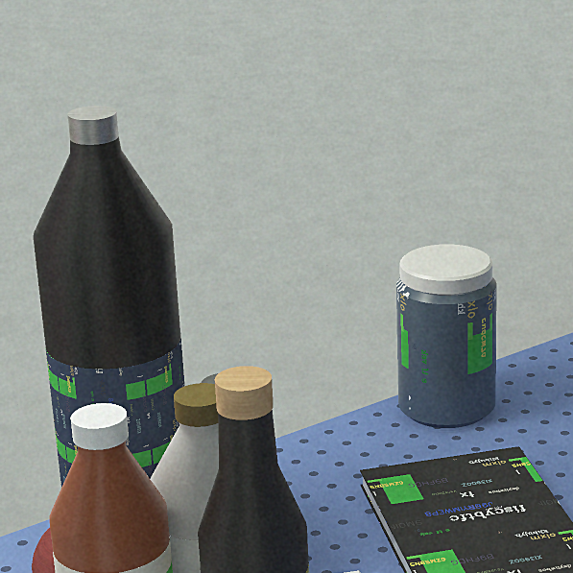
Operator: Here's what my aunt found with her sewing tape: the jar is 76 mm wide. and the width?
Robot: 76 mm
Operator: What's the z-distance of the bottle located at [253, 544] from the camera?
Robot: 909 mm
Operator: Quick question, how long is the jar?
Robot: 144 mm
